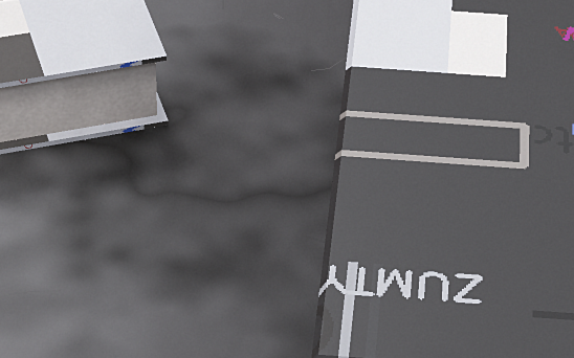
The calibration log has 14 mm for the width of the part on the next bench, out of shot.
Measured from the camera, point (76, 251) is 376 mm away.
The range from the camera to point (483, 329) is 261 mm.
